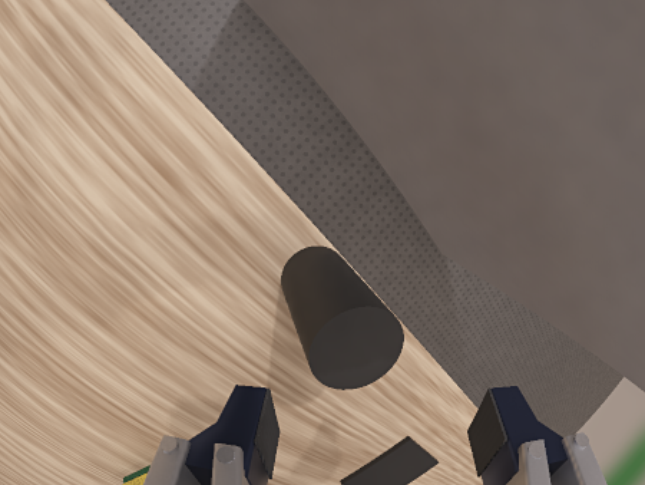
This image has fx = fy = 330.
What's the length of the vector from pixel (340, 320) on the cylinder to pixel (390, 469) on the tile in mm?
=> about 243 millimetres
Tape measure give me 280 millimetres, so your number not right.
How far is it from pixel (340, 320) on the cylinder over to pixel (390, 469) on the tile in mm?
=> 280 millimetres
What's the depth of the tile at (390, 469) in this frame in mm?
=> about 295 millimetres
